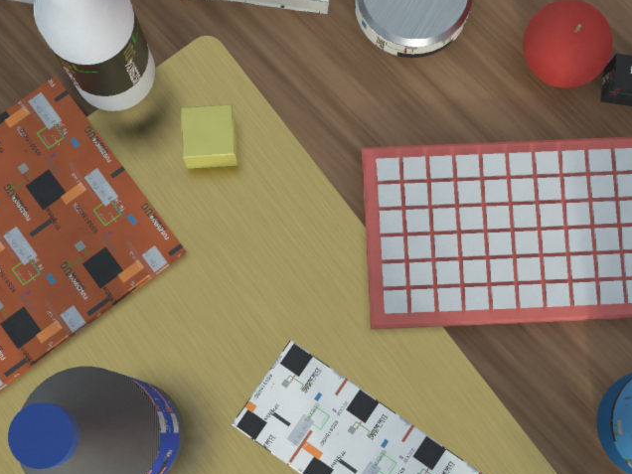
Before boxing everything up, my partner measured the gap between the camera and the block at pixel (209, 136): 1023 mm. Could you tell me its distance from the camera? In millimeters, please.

Depth: 1023 mm.

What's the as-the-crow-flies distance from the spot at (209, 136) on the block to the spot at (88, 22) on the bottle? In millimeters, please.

176 mm

